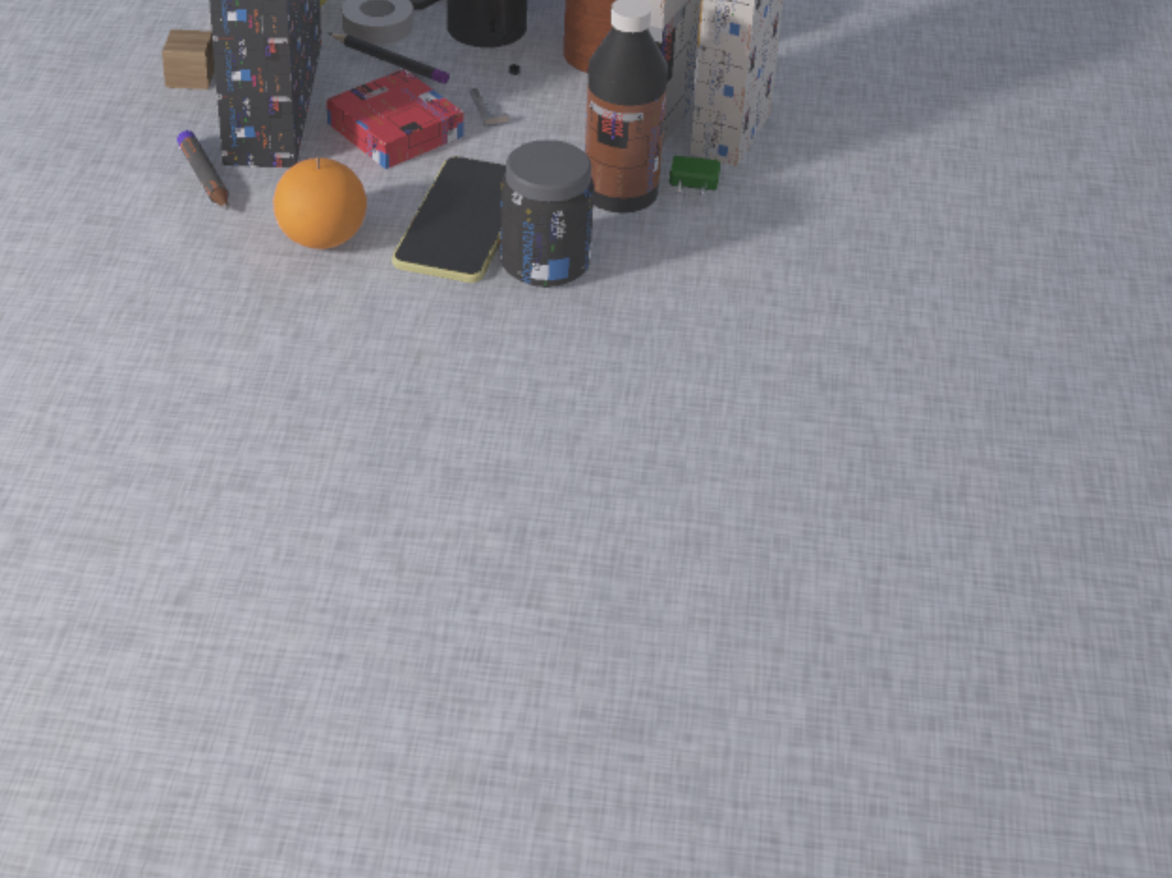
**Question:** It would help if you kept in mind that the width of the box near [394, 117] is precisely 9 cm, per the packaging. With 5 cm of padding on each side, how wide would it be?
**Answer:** 19 cm

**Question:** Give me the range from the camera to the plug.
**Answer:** Roughly 172 cm

